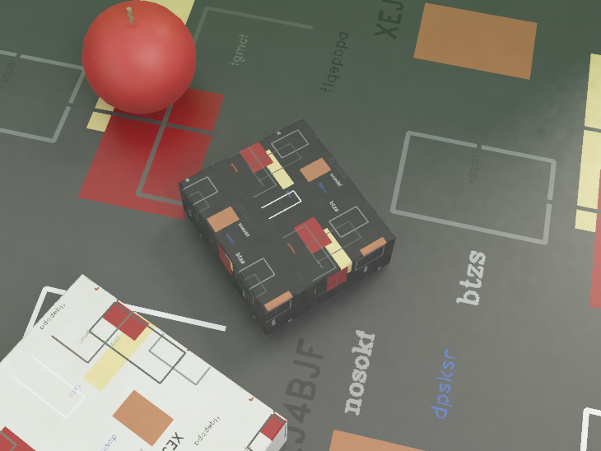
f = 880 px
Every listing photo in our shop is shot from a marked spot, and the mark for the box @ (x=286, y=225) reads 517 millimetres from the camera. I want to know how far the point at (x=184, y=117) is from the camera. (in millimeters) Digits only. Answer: 596
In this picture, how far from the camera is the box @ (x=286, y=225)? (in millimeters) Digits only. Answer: 517
